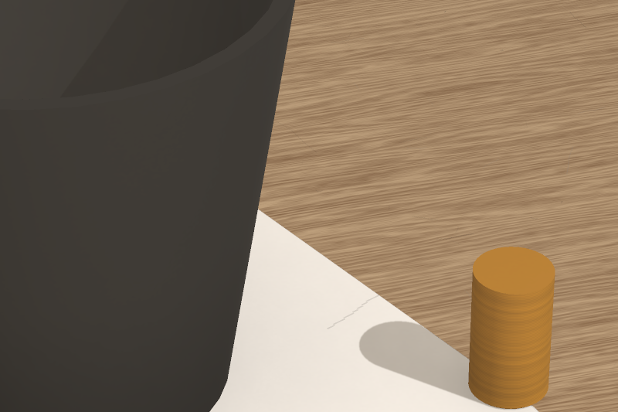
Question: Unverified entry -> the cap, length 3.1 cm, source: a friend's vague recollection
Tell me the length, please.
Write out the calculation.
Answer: Distance ≈ 50.0 cm
Edges: (507, 408), (515, 246)
Size in pixels = √((515 − 507)² + (408 − 246)²) = 162 px
Focal length ≈ 2840 px
Real size = distance × size in pixels ÷ focal length = 50.0 × 162 ÷ 2840 = 2.9 cm
